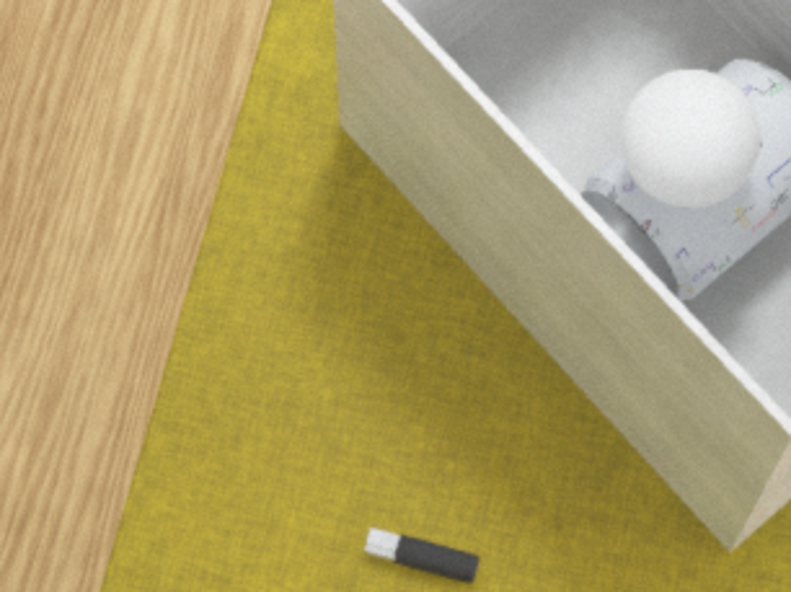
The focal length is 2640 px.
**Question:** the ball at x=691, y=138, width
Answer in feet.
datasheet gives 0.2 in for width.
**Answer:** About 0.2 feet, going by the photo. Is 0.2 in a typo?

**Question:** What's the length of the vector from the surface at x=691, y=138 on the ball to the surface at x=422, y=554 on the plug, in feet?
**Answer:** about 0.8 feet

